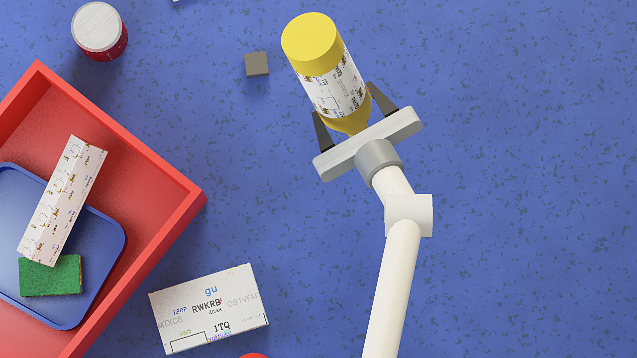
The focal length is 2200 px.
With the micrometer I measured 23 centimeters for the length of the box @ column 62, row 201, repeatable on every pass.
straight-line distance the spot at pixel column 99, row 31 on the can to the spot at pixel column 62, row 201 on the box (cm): 30
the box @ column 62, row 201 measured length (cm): 23
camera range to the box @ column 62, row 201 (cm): 382
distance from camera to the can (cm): 384
